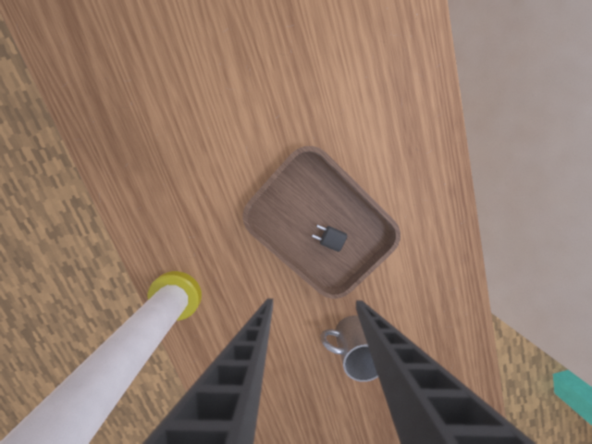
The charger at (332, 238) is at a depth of 0.42 m.
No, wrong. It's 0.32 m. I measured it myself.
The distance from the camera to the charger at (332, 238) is 0.32 m.
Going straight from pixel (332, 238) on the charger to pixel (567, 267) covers 0.437 m.
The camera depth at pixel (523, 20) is 0.383 m.
